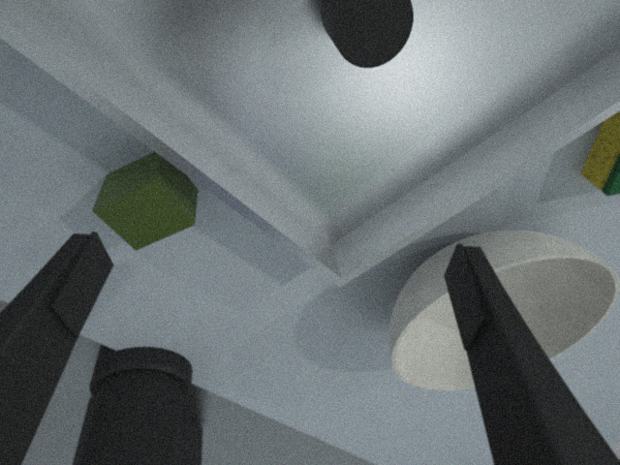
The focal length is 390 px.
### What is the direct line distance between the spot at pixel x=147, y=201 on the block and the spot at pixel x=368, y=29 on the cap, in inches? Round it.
6

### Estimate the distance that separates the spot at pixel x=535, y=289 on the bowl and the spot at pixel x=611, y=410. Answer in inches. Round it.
22

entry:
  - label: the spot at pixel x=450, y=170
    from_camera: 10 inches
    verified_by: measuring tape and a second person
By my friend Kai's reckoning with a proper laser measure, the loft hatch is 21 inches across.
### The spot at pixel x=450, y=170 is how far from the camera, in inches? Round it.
10

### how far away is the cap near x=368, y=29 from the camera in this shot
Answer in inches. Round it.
6

